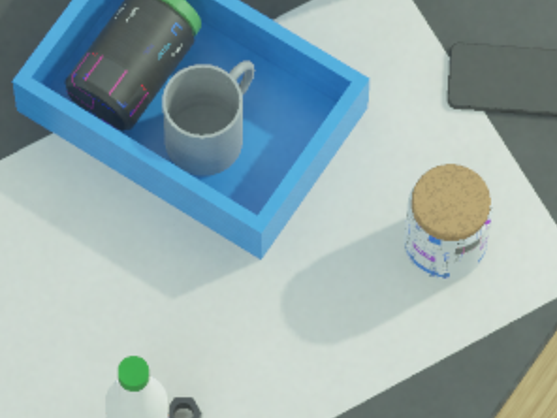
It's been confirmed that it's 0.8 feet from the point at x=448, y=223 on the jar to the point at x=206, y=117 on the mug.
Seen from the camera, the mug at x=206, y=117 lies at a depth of 9.4 feet.
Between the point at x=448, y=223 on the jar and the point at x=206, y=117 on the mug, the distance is 0.8 feet.
